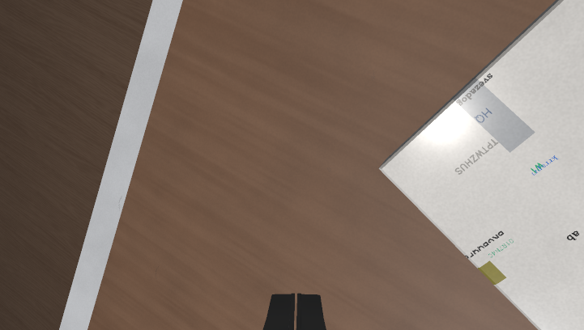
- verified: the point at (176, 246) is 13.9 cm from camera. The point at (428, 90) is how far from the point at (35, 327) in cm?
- 168.7 cm
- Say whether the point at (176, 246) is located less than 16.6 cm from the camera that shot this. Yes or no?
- yes
